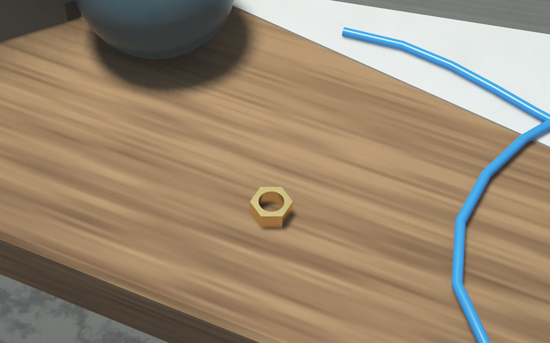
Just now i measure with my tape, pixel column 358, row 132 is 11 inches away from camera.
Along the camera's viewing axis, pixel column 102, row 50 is 11.7 inches out.
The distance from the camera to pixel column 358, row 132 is 11 inches.
